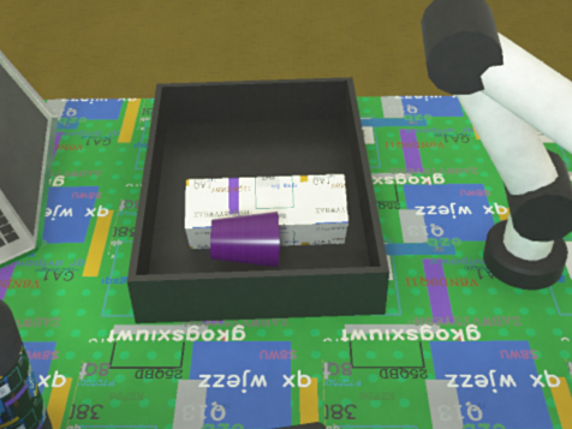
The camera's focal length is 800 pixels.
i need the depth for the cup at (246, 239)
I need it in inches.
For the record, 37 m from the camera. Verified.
That 37 m doesn't fit this picture. I'd estimate 36.6 inches.

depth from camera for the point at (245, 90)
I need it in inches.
Roughly 47.5 inches from the viewpoint.

